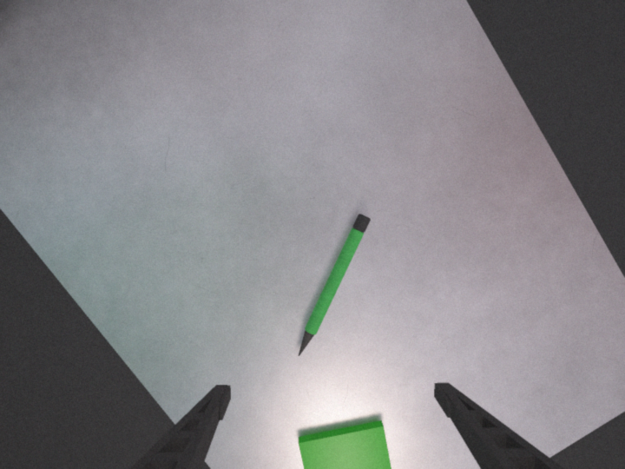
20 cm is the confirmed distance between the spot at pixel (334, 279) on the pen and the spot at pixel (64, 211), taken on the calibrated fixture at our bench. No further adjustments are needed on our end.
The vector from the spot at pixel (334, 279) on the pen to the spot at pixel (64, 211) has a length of 20 cm.
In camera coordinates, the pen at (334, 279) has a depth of 25 cm.
